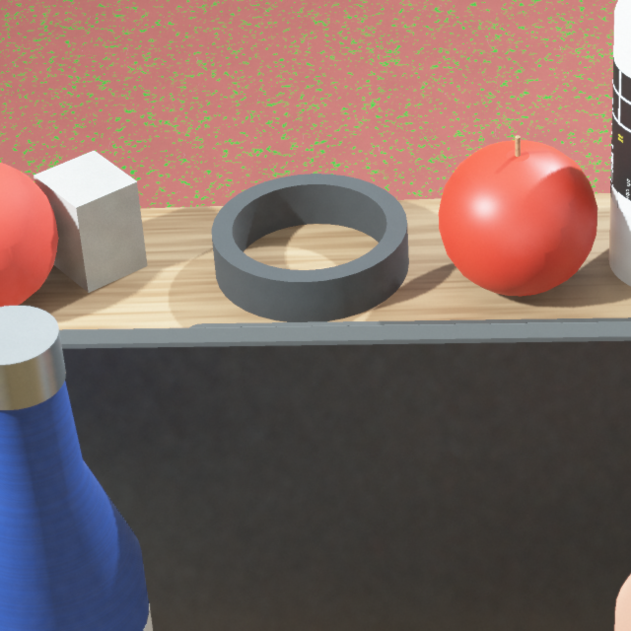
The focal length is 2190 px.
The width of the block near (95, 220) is 4.1 cm.
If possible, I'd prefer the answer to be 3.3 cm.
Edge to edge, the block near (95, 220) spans 4.1 cm.
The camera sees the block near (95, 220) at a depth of 105.6 cm.
